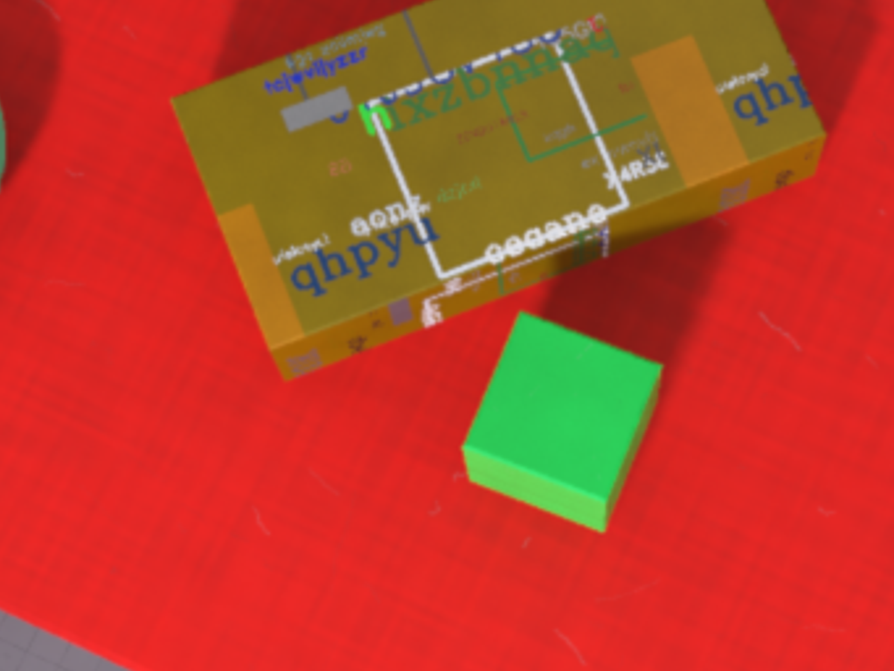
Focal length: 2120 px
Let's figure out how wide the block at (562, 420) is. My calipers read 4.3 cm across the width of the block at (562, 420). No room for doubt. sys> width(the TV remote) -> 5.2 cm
4.3 cm
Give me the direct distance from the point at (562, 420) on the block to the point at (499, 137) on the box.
8.6 cm
